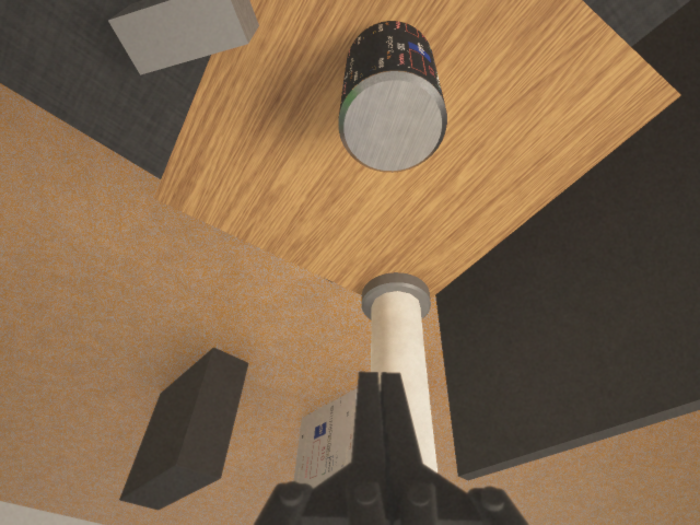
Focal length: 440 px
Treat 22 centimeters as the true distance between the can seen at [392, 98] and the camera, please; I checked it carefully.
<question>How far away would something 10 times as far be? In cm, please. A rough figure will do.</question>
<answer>220</answer>
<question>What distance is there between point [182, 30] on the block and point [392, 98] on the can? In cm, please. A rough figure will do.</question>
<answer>13</answer>
